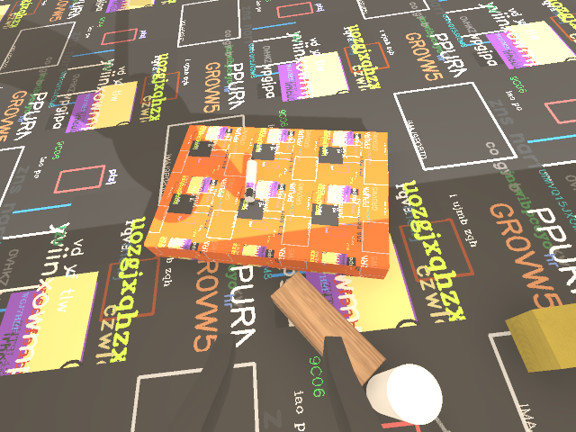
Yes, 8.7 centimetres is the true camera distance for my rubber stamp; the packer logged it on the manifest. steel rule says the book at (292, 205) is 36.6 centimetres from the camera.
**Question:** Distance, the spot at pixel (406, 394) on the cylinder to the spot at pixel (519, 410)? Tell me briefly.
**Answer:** 16.3 centimetres

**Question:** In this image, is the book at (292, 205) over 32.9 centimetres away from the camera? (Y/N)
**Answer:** Y

